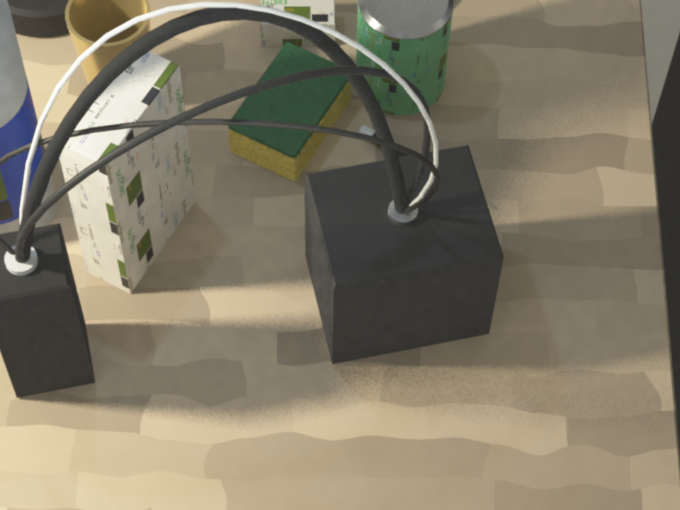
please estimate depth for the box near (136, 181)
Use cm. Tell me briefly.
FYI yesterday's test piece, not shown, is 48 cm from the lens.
Looks like 118.1 cm.
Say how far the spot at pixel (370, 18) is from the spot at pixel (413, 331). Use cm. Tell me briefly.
Close to 24.5 cm.
